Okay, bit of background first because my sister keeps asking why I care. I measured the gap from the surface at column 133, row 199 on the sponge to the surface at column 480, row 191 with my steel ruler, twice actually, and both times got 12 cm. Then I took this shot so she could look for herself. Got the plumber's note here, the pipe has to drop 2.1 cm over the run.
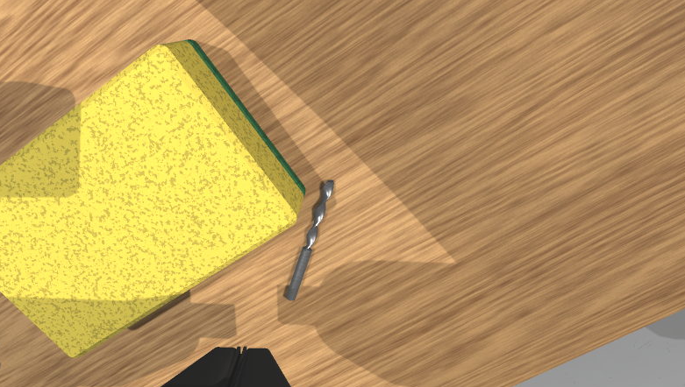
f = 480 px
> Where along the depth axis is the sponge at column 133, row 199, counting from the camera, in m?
0.154 m.
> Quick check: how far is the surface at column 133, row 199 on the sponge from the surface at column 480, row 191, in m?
0.12 m.
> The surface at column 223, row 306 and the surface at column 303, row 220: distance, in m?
0.053 m.
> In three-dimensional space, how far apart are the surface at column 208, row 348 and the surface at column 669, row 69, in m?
0.207 m.
